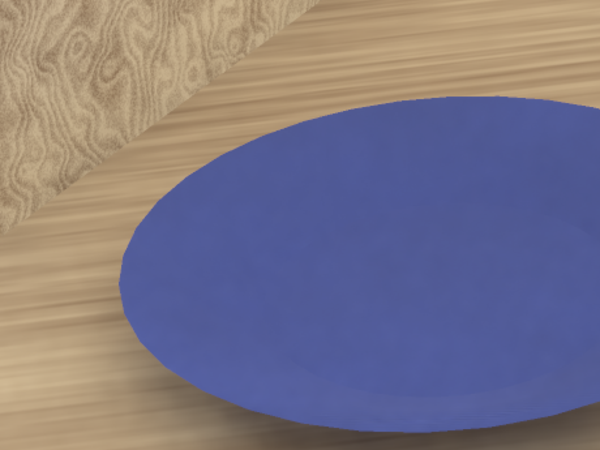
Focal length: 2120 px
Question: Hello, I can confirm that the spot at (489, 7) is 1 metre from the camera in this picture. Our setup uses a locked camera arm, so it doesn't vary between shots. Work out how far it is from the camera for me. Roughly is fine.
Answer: 1 metre

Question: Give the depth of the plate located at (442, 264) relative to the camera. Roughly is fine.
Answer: around 0.79 metres

